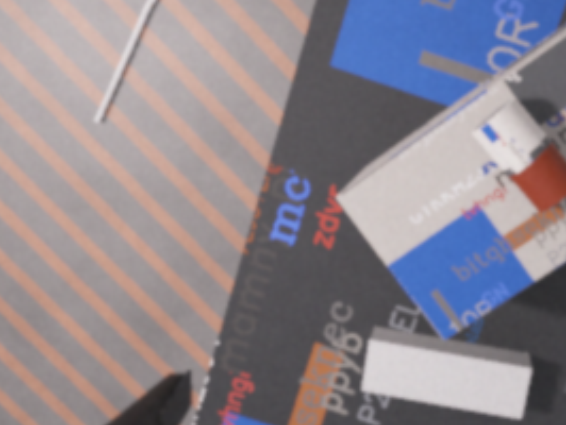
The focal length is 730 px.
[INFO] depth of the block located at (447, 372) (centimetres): 45.3
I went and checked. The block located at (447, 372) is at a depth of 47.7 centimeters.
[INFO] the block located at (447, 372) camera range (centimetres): 47.7
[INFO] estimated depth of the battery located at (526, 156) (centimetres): 33.1
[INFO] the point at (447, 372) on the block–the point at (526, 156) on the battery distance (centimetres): 19.9
